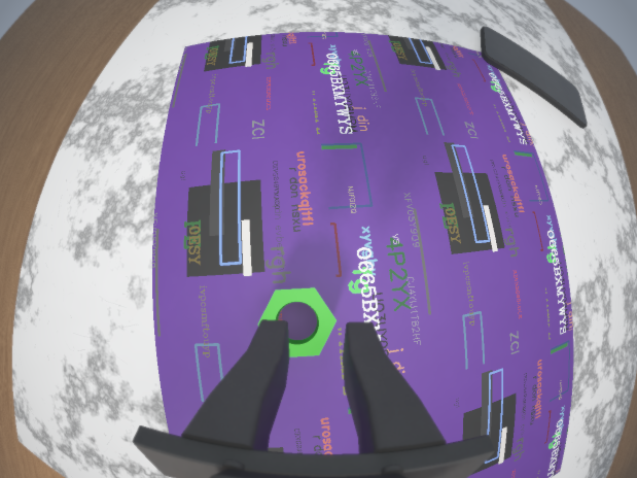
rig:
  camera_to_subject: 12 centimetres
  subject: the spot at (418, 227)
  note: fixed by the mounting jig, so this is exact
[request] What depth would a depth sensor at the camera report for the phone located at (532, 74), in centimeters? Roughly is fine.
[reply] Depth: 15 centimetres.
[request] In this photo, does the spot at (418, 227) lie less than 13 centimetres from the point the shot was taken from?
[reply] Yes.
